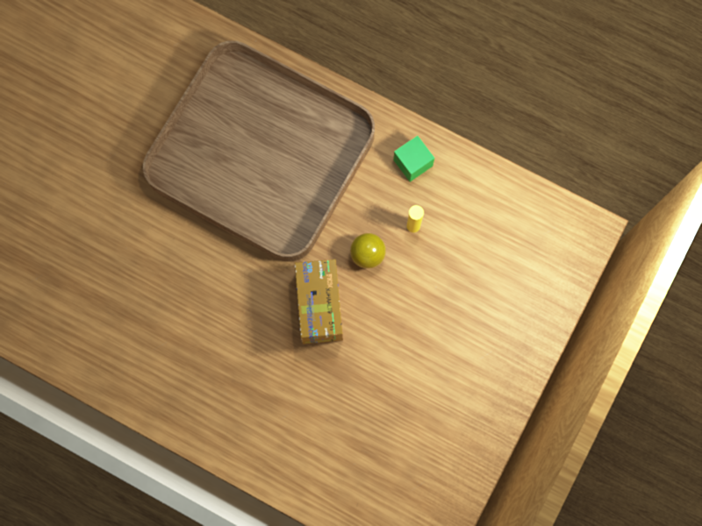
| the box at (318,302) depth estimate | 172 centimeters |
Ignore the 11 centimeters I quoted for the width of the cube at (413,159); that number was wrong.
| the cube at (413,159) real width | 5 centimeters |
